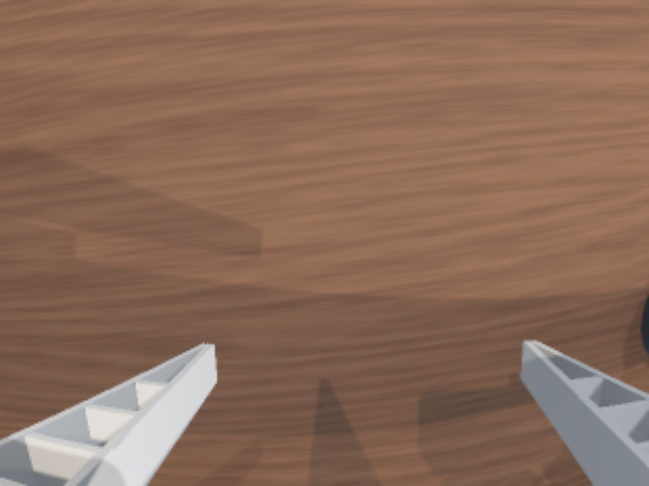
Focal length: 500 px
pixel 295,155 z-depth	22 cm
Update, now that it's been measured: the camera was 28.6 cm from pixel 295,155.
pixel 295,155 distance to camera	28.6 cm
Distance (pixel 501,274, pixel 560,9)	17.4 cm
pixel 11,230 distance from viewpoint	29.4 cm
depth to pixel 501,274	31.5 cm
